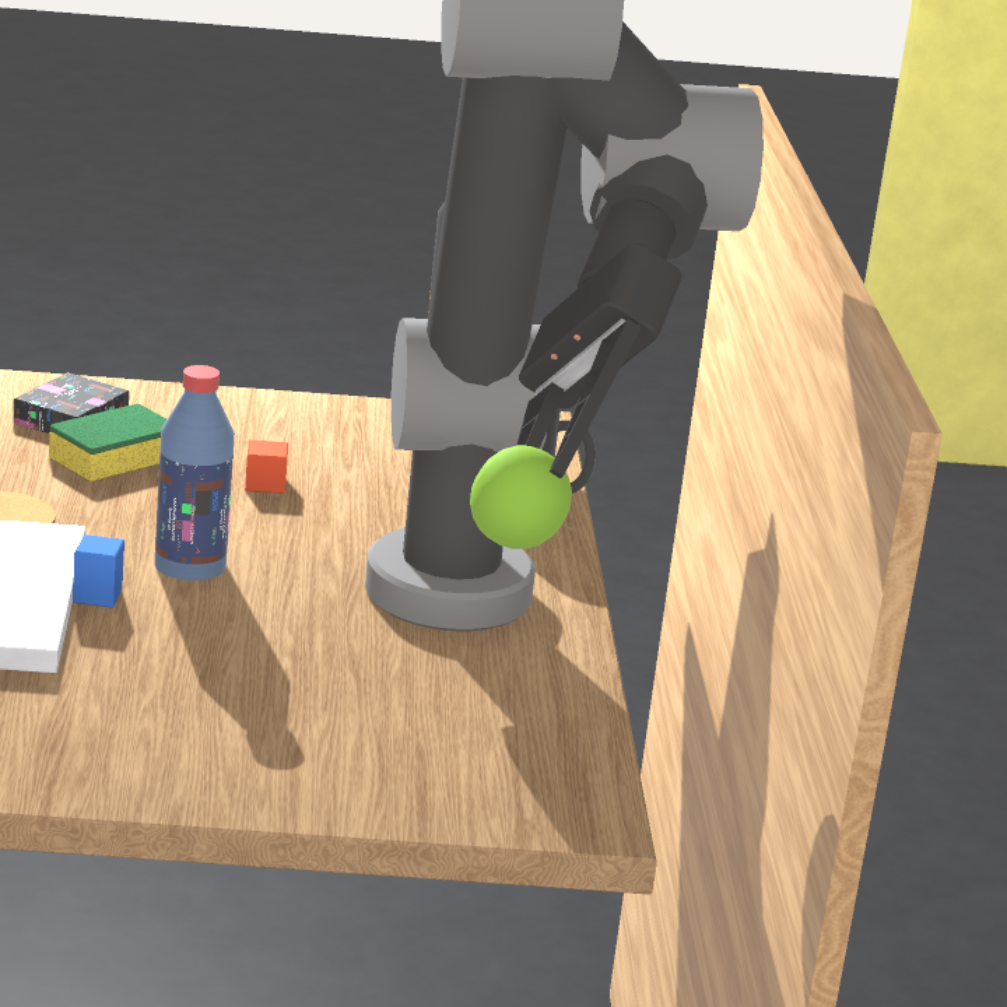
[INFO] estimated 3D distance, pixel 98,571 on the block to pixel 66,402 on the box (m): 0.4
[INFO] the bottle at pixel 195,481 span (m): 0.2
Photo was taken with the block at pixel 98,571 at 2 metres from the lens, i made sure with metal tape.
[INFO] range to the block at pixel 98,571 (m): 2
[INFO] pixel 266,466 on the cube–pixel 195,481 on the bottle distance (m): 0.2
